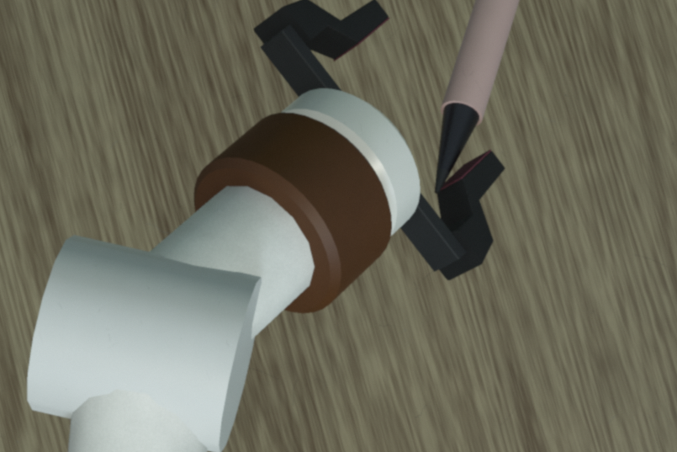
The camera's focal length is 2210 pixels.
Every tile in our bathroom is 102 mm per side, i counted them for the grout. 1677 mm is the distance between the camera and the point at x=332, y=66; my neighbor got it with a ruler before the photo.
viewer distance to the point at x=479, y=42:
893 mm.
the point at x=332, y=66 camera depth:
1677 mm.
